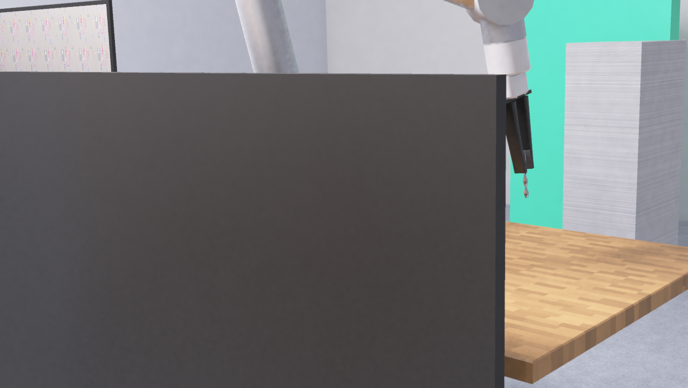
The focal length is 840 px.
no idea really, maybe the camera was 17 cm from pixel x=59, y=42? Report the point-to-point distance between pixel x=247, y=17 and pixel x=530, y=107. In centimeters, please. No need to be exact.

270

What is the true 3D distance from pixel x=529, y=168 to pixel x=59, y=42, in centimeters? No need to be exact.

107

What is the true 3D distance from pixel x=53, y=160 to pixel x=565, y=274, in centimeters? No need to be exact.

94

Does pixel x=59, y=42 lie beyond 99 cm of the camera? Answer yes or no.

Yes.

